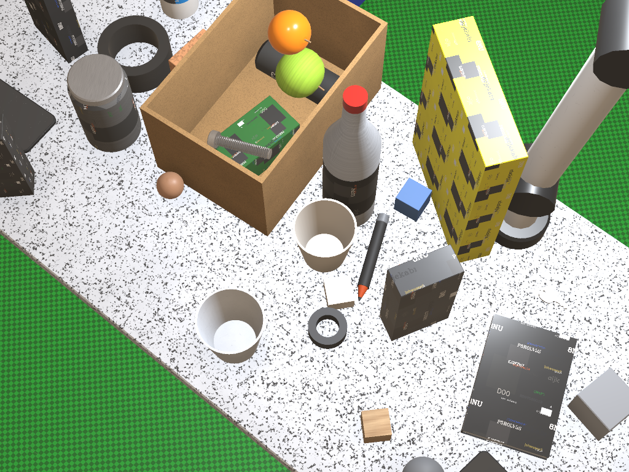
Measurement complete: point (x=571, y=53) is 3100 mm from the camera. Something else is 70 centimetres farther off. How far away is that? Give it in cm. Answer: 380 centimetres
